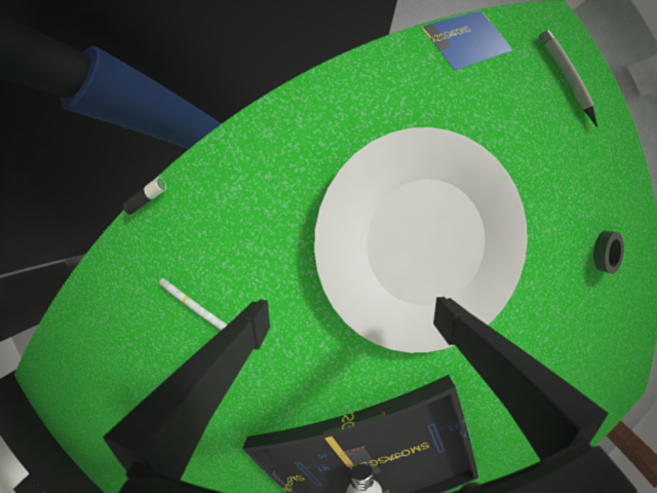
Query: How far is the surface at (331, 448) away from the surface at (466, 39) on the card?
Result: 442mm
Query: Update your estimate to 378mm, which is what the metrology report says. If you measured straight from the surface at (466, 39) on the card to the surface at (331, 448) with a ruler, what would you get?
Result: 378mm
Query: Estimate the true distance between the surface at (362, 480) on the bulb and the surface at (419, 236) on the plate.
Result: 220mm
